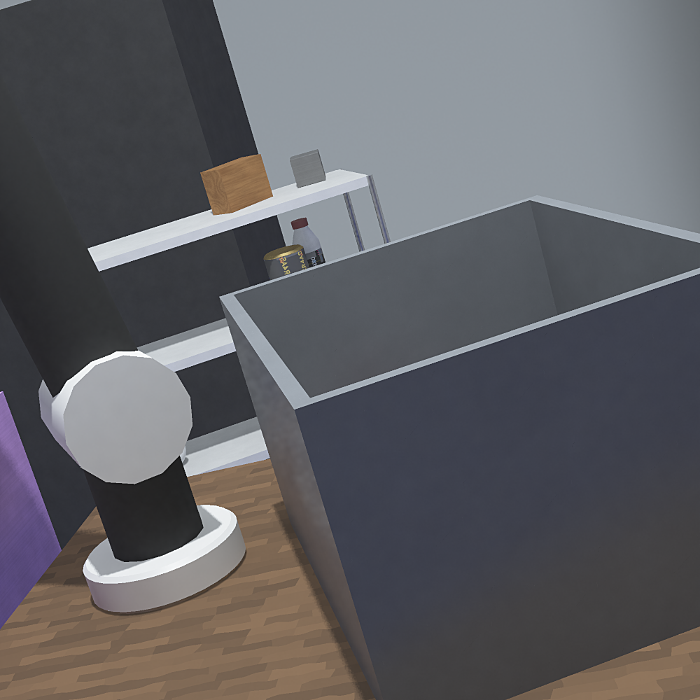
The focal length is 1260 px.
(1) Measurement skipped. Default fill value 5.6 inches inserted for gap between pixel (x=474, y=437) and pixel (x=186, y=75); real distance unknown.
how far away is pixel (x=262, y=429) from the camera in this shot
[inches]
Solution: 43.6
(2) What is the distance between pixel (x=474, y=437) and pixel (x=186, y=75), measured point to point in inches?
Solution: 90.4
